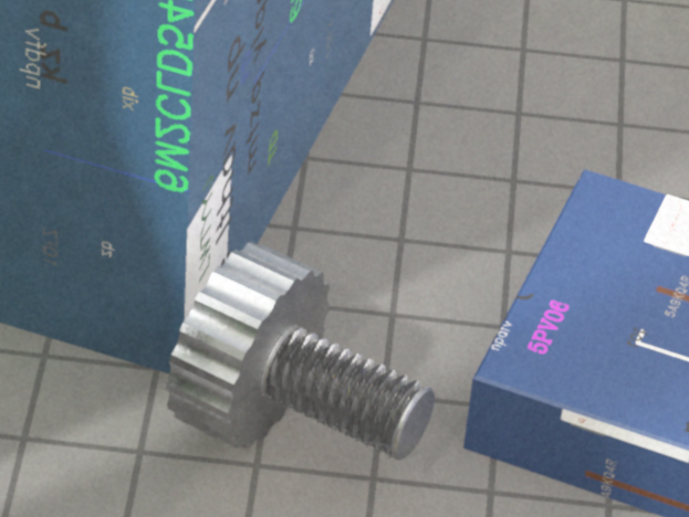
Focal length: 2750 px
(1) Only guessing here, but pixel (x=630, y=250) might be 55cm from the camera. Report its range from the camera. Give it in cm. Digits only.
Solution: 70.9
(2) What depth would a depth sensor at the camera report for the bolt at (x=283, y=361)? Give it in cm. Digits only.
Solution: 66.8
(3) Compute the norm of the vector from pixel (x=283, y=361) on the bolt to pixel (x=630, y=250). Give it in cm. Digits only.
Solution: 10.1
